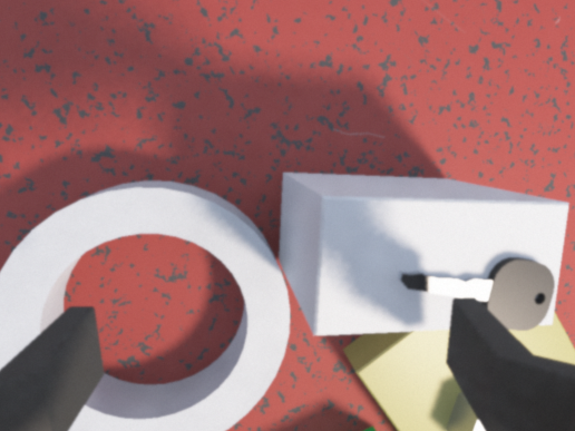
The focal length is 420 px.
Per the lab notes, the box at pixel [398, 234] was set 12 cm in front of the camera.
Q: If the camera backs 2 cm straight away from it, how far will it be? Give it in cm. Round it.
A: It works out to 14 cm.
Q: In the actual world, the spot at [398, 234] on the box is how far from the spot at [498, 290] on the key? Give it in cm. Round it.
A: I get 4 cm.
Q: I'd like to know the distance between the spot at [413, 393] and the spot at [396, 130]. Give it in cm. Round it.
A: Straight line: 12 cm.
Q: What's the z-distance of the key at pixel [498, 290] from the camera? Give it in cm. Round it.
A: The camera is 12 cm from the key at pixel [498, 290].
